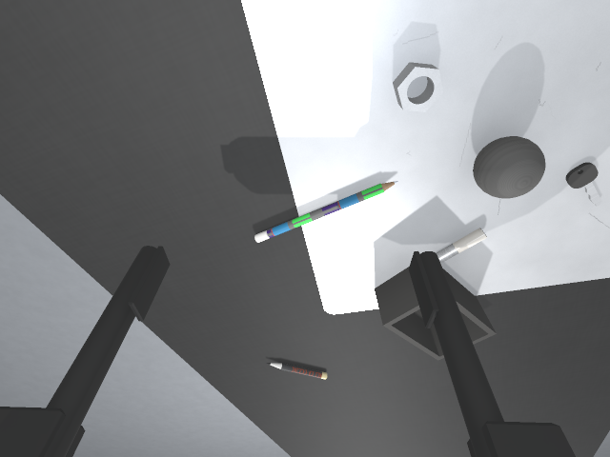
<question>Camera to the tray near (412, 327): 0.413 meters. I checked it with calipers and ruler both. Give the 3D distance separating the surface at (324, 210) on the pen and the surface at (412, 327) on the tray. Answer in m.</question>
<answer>0.205</answer>
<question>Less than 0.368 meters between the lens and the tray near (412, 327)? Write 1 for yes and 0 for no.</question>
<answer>0</answer>
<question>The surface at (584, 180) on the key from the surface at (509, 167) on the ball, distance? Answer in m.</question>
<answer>0.126</answer>
